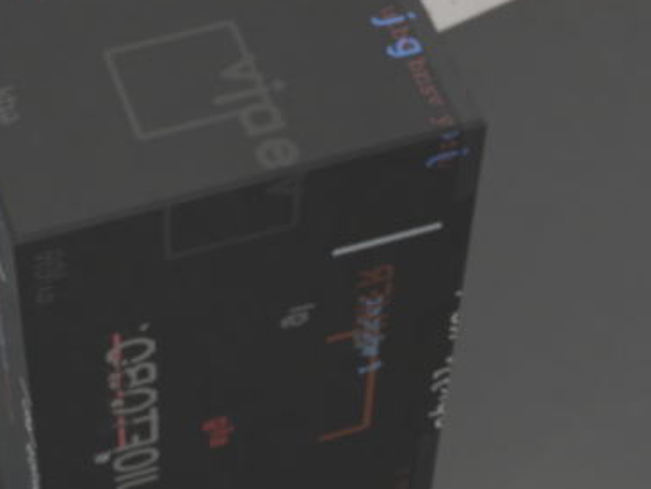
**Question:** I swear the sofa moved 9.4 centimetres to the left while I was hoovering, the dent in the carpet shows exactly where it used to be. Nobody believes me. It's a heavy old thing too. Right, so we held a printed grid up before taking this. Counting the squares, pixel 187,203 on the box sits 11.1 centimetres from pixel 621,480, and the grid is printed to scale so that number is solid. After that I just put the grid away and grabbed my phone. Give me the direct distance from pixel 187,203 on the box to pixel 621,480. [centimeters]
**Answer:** 11.1 centimetres.

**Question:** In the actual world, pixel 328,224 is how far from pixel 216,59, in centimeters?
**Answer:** 2.1 centimetres.

